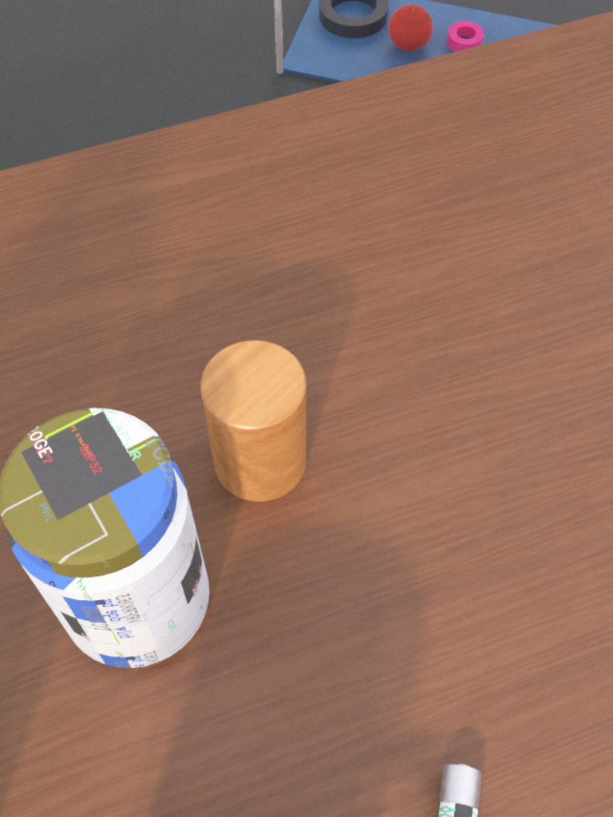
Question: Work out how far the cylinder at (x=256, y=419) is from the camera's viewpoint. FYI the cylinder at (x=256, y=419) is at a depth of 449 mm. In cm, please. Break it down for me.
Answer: Distance from the camera = 44.9 cm (as stated)
There's nothing to calculate: the depth is 44.9 cm.
